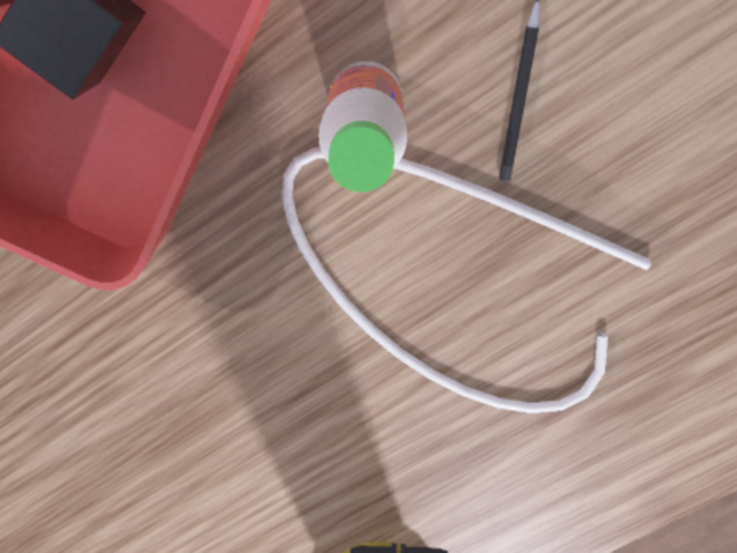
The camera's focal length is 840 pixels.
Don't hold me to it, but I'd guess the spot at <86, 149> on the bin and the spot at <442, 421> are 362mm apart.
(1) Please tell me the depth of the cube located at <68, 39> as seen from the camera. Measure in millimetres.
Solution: 434mm.
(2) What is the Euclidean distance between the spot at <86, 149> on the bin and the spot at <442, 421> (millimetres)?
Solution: 299mm.
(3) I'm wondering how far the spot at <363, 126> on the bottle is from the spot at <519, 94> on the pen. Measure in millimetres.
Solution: 154mm.
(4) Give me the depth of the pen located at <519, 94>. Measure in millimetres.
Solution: 490mm.
